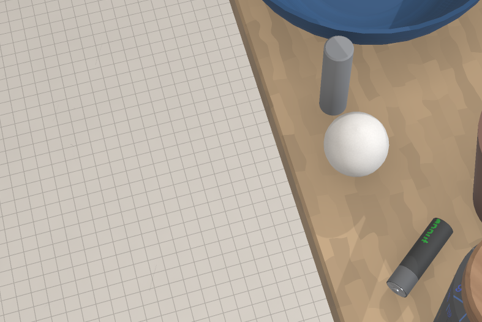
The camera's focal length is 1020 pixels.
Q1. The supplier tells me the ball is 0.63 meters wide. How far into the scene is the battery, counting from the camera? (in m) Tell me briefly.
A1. About 0.594 meters.

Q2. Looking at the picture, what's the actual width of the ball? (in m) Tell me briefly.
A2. About 0.039 meters, going by the photo. Is 0.63 meters a typo?

